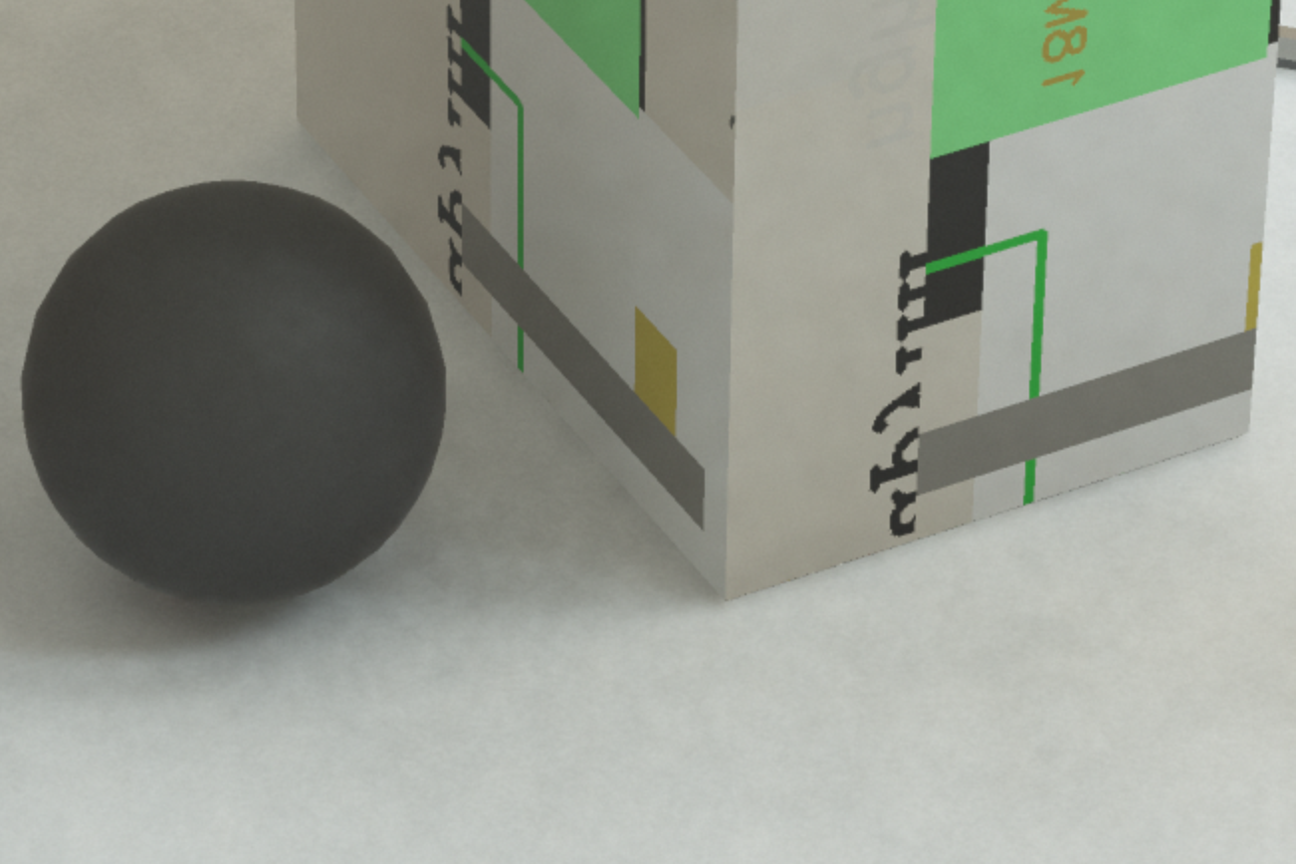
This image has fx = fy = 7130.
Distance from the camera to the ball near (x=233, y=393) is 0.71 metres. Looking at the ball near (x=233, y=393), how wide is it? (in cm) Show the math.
Depth = 71.0 cm (as stated)
Endpoints: (22, 392), (444, 392)
Apparent size = 444 − 22 = 422 px
Actual size = depth × apparent size / focal length = 71.0 × 422 / 7130 = 4.2 cm
